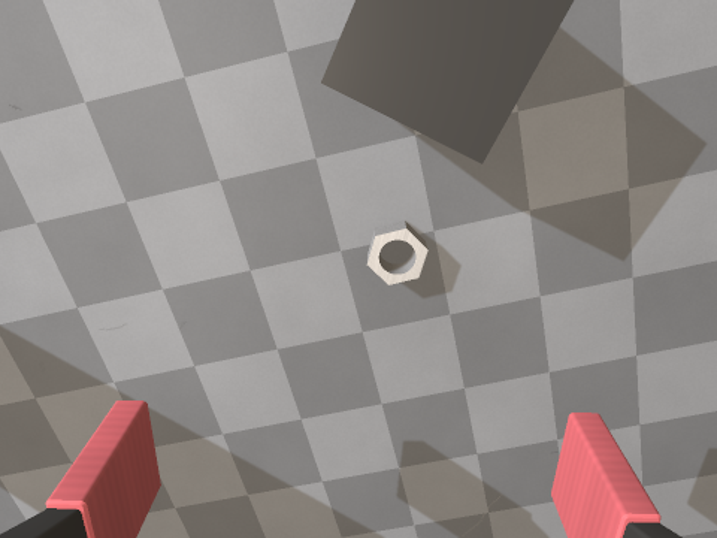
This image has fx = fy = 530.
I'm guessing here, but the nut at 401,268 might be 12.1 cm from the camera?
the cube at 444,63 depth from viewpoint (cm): 10.7
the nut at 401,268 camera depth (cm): 16.2
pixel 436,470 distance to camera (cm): 19.6
